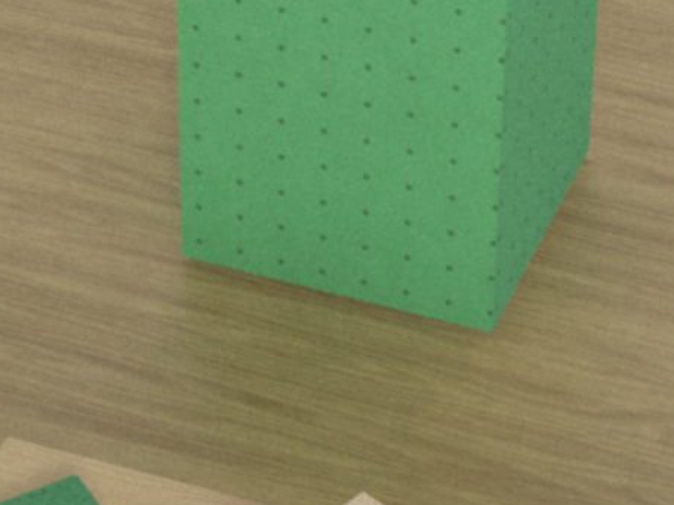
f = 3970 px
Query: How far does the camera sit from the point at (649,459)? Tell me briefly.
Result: Seen from the camera, the point at (649,459) lies at a depth of 3.33 m.
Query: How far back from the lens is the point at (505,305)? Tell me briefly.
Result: The depth of the point at (505,305) is 3.48 m.
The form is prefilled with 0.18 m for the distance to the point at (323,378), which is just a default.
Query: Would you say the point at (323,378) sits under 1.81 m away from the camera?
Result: No
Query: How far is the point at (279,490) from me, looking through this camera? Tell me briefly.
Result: The point at (279,490) has a depth from the camera of 3.3 m.
